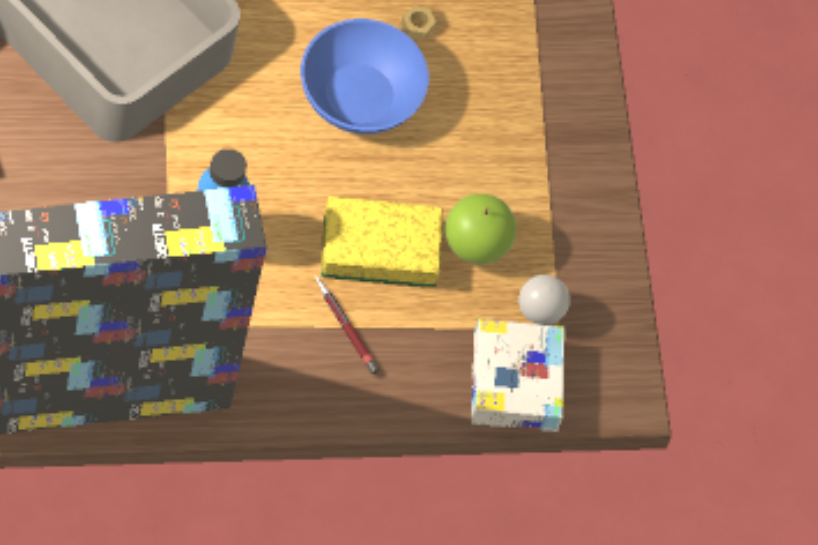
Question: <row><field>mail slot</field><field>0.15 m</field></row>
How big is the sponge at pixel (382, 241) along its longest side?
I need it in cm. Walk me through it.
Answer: Depth ≈ 381.6 cm
Edge pixels: (324, 236), (439, 247)
Span in pixels = √((439 - 324)² + (247 - 236)²) = 116 px
Focal length ≈ 4500 px
Physical span = depth · span in pixels / focal length = 381.6 · 116 / 4500 = 9.8 cm
